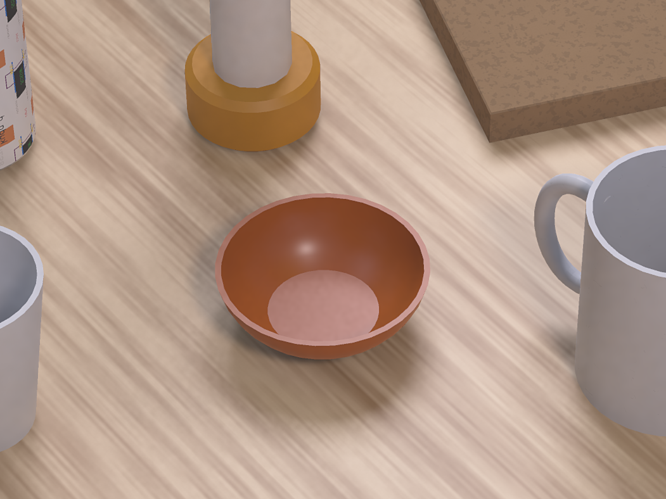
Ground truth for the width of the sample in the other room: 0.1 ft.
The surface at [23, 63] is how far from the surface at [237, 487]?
about 0.9 ft
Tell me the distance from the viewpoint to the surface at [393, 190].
about 4.8 ft
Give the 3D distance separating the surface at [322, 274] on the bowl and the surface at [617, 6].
about 0.8 ft
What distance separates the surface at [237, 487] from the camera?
about 4.4 ft
